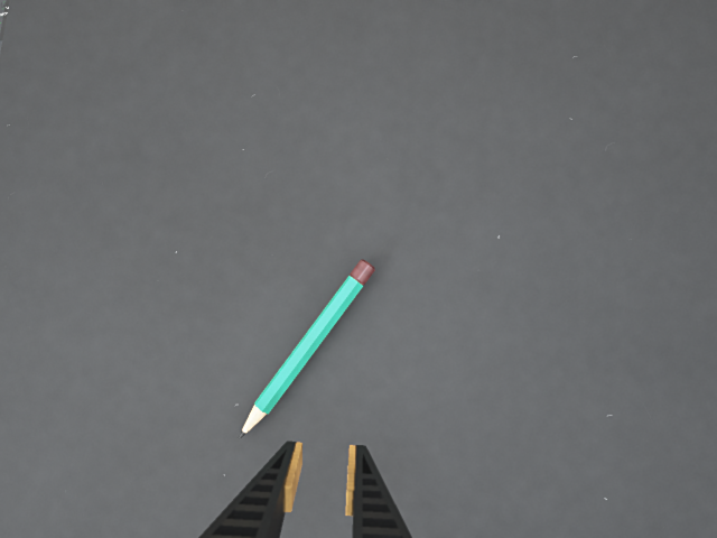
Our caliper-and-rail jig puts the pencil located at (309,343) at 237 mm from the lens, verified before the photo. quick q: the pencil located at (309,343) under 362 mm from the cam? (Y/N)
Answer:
Y
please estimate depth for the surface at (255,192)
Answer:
270 mm
